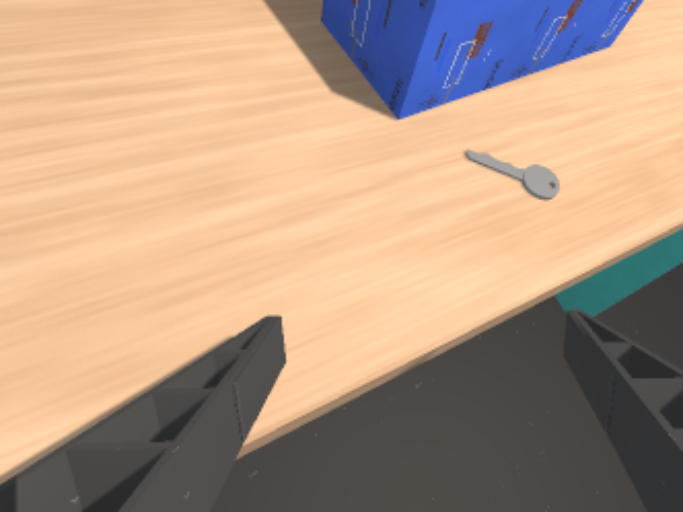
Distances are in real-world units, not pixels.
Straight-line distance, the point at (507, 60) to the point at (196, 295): 198 mm.
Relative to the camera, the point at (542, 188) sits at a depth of 230 mm.
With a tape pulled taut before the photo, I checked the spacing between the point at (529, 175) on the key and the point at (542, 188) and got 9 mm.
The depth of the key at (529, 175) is 225 mm.
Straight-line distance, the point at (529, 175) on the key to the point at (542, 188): 9 mm.
